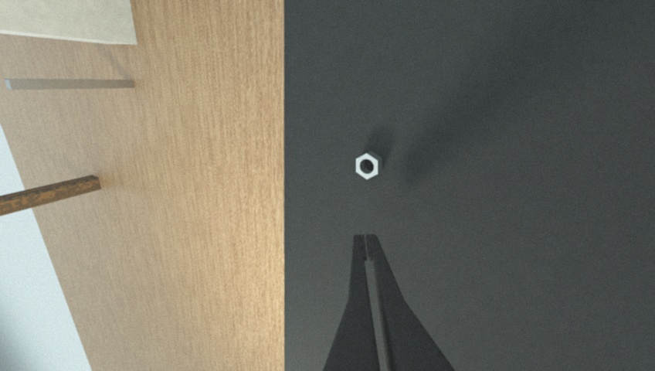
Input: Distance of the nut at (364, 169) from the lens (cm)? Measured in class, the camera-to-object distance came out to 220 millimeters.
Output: 22 cm
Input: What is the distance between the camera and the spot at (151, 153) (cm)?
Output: 226.2 cm
